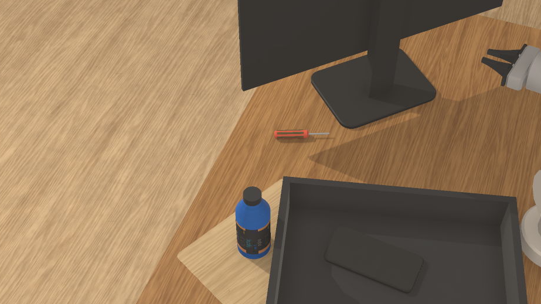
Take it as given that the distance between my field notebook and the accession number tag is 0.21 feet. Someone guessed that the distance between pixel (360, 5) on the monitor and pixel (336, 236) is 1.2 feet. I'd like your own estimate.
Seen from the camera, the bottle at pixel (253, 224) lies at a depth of 4.2 feet.
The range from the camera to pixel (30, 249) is 7.6 feet.
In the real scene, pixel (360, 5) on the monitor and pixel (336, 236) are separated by 1.4 feet, point to point.
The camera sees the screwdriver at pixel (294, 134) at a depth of 5 feet.
